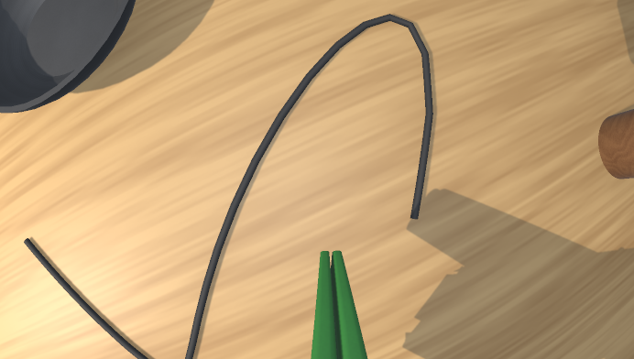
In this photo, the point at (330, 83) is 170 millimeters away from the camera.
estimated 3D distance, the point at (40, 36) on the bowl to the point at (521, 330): 309 millimeters
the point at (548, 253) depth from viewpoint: 169 millimeters
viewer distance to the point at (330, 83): 170 millimeters
